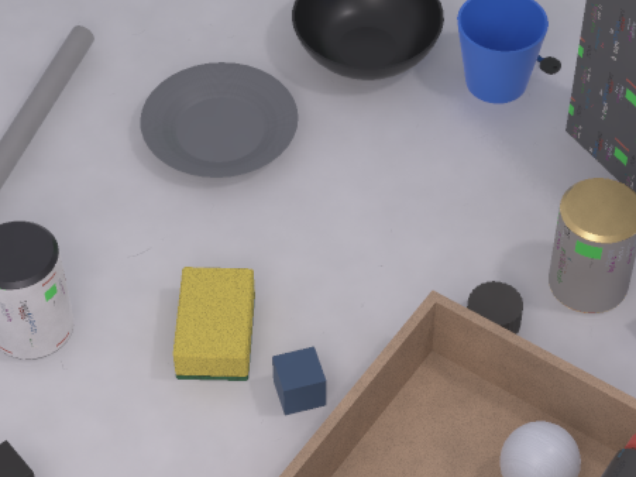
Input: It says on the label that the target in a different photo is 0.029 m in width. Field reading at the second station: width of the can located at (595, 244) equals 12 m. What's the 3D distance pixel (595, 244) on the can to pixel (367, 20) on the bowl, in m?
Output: around 0.44 m
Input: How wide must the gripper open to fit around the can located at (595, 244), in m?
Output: I think there's been a mix-up: it looks like 0.07 m, not 12 m.
